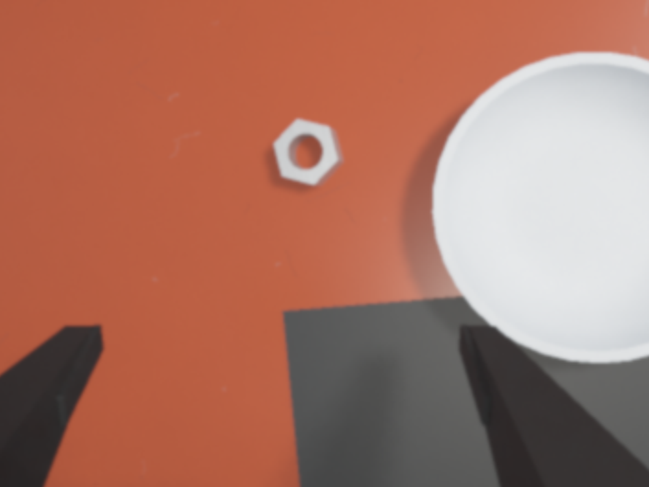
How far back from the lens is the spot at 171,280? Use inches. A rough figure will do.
Approx. 10 in

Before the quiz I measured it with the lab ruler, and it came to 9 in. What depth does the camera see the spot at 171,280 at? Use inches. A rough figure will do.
9 in

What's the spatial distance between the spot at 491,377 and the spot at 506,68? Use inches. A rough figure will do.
Approx. 4 in

